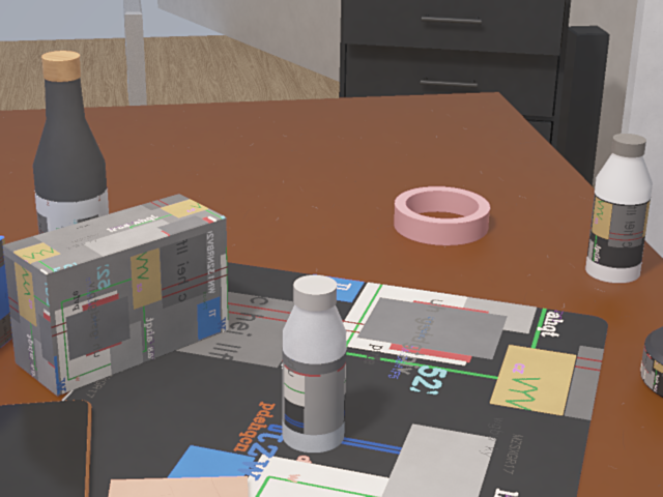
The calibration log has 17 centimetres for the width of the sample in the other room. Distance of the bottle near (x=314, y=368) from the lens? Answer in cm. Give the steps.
Physical size ≈ 4.4 cm
Endpoints: (283, 363), (345, 363)
Size in pixels = 345 - 283 = 62 px
Focal length ≈ 1200 px
Distance from the camera = focal length * physical size / size in pixels = 1200 * 4.4 / 62 = 85.2 cm
